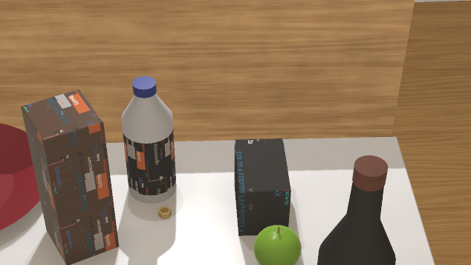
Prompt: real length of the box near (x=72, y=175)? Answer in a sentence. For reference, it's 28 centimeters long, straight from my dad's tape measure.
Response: You said it's 28 centimeters.

